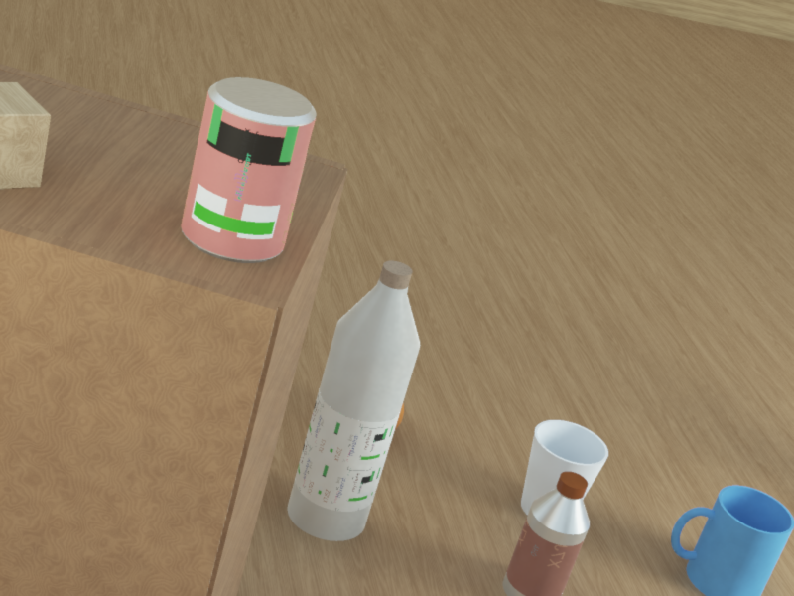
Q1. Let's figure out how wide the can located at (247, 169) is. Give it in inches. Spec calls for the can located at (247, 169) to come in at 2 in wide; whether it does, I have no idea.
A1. approximately 3 in

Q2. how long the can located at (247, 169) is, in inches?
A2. approximately 5 in

